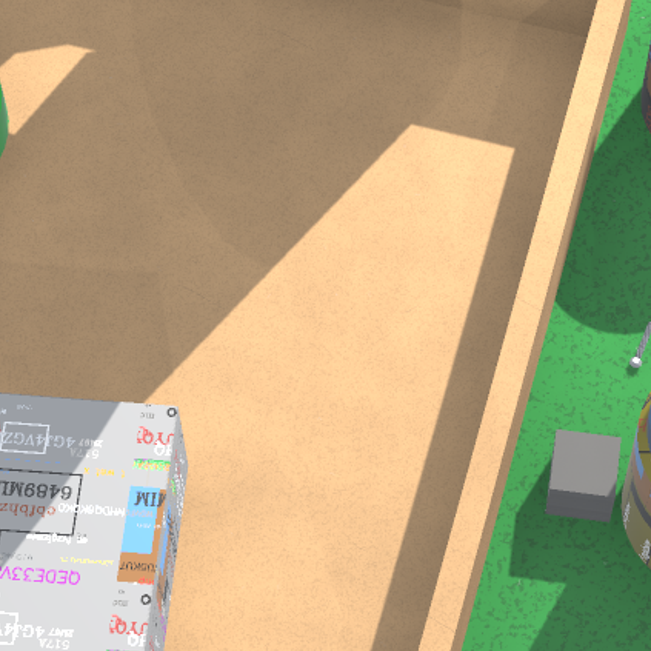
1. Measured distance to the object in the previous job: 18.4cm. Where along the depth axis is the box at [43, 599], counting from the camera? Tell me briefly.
The depth is 96.7cm.
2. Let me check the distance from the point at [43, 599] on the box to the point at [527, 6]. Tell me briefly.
That's roughly 39.2cm.
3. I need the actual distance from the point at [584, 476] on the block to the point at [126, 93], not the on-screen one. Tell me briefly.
Estimated: 30.4cm.
